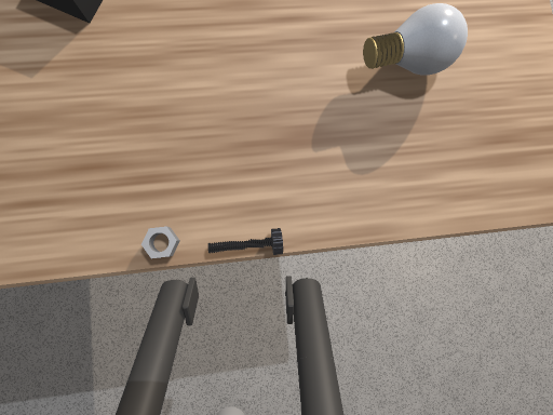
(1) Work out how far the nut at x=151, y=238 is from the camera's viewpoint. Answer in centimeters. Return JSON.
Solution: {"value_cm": 17.2}
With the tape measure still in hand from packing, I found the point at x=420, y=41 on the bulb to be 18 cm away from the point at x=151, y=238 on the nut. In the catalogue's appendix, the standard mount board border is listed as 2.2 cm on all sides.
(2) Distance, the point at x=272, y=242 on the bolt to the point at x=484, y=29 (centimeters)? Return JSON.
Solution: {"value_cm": 19.9}
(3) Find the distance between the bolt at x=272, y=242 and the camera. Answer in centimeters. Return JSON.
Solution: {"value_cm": 17.2}
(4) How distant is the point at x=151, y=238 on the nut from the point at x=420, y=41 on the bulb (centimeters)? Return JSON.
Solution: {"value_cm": 18}
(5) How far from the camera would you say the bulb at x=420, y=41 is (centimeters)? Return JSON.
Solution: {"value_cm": 17.3}
